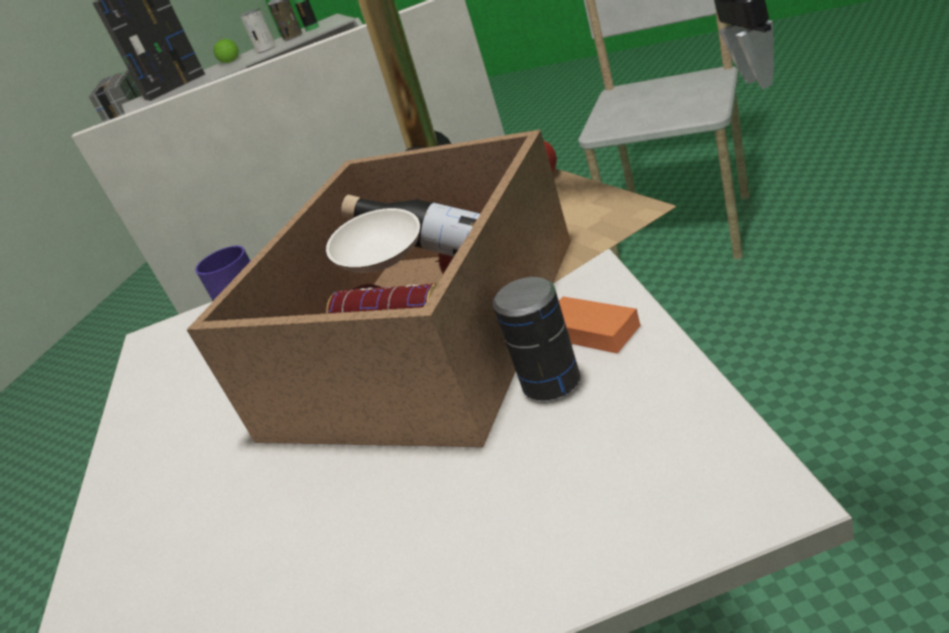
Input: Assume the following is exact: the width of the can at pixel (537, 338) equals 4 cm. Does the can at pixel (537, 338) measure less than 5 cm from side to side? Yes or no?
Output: Yes
